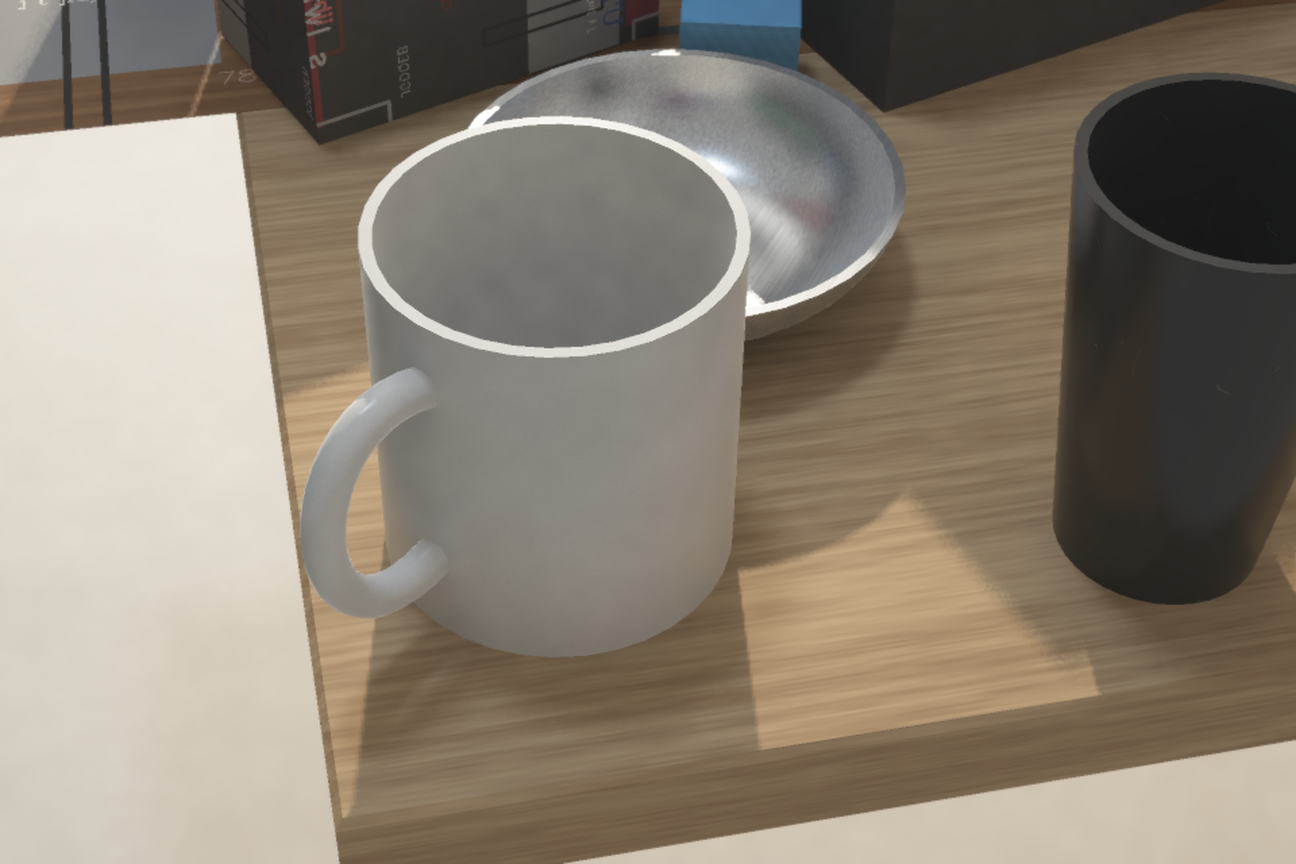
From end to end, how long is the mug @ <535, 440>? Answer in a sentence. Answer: The true length of the mug @ <535, 440>, not its pixel size, is 127 millimetres.
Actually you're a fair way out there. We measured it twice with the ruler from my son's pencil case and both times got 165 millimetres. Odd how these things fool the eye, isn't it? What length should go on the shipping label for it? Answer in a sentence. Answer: The span of the mug @ <535, 440> along its longest direction is 165 millimetres.
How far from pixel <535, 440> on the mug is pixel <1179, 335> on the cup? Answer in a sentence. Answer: Taking depth into account, pixel <1179, 335> on the cup and pixel <535, 440> on the mug are 182 millimetres apart.
